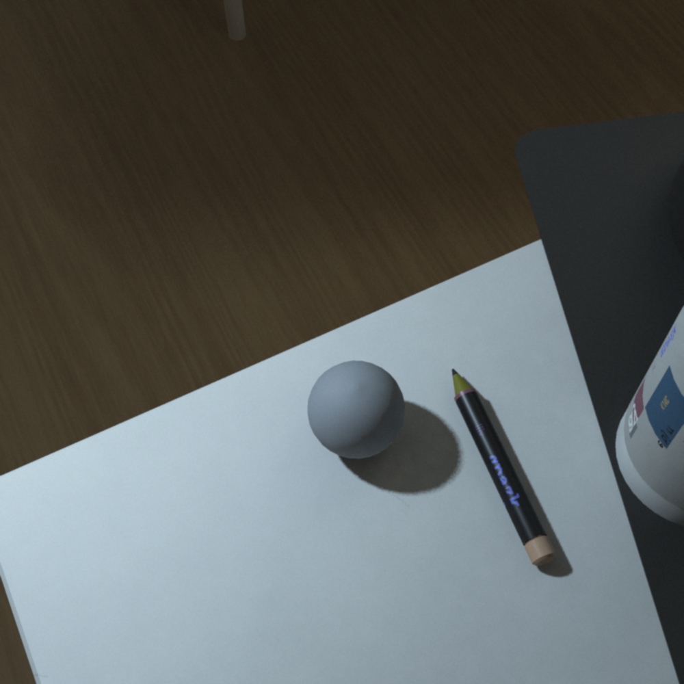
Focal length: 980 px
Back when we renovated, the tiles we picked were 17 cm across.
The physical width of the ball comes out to 4 cm.
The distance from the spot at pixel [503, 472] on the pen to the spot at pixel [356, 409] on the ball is 7 cm.
